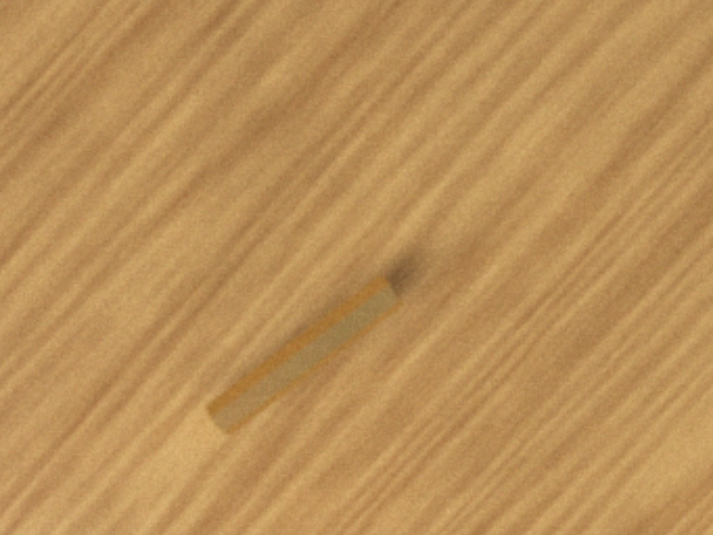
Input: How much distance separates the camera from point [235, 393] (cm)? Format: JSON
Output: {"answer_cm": 17.6}
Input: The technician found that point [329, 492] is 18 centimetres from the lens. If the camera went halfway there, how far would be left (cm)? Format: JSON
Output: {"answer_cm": 9}
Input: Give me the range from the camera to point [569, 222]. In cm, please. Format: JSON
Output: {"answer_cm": 17.5}
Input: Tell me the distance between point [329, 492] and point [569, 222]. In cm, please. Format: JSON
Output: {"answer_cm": 7.6}
